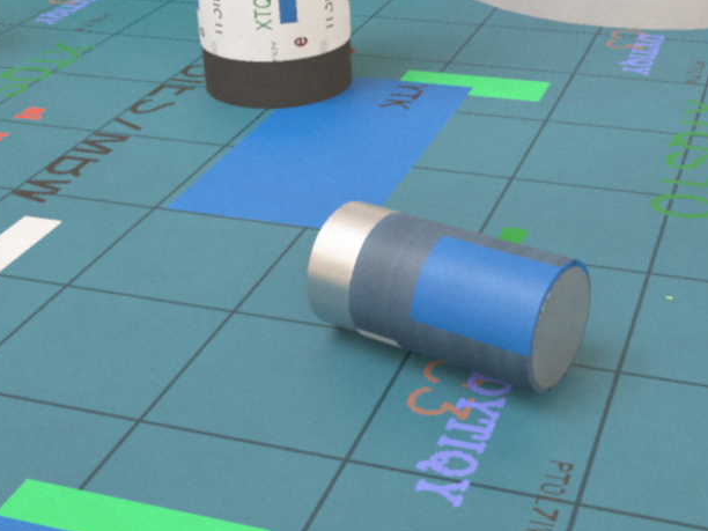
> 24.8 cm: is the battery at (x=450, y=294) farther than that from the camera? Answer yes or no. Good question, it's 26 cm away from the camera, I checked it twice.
Yes.
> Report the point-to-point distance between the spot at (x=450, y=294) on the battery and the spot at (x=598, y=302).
5.7 cm.
